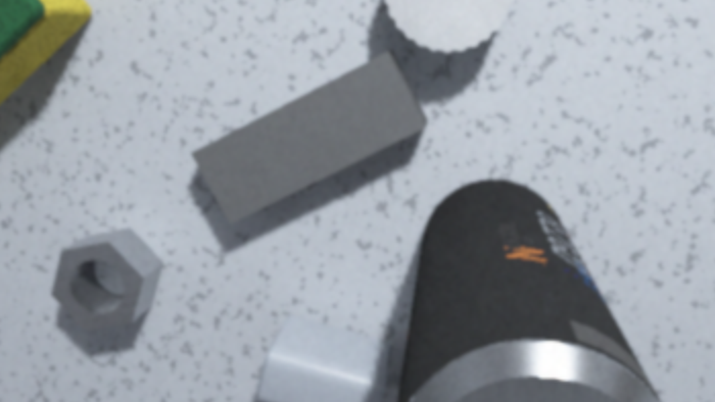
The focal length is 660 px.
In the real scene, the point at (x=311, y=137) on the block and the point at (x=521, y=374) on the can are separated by 13.4 cm, point to point.
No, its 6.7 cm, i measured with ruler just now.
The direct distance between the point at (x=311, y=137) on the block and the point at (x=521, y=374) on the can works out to 6.7 cm.
